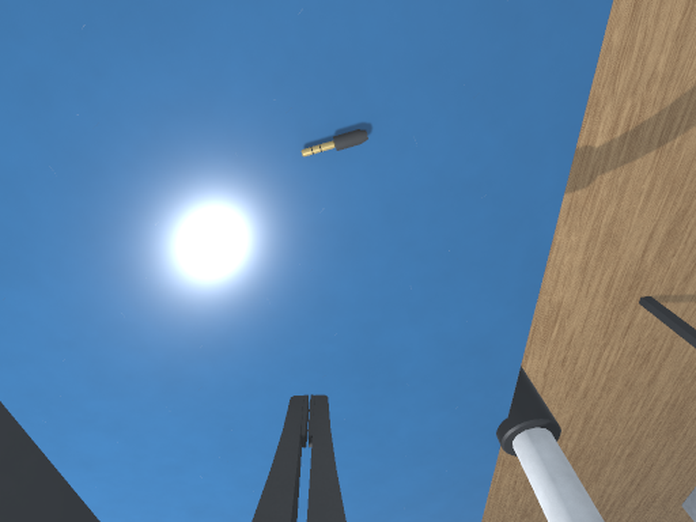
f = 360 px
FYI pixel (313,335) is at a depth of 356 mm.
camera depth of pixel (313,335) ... 356 mm.
